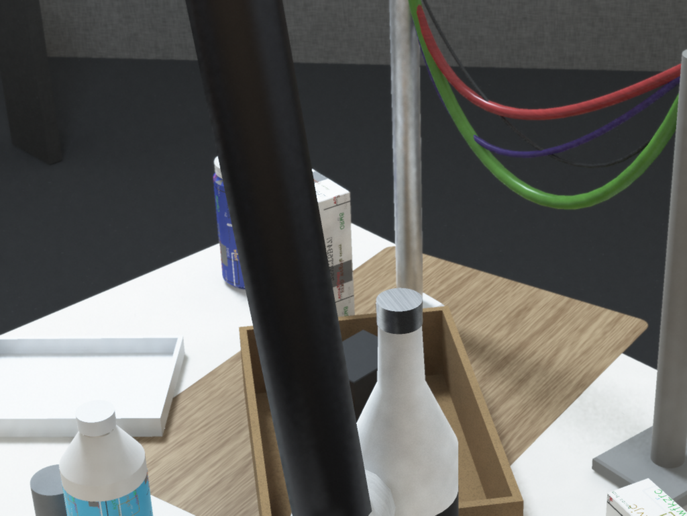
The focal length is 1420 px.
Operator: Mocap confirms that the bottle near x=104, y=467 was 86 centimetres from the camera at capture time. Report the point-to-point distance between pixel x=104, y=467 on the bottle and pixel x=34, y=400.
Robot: around 24.6 centimetres
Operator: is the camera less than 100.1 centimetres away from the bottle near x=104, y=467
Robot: yes
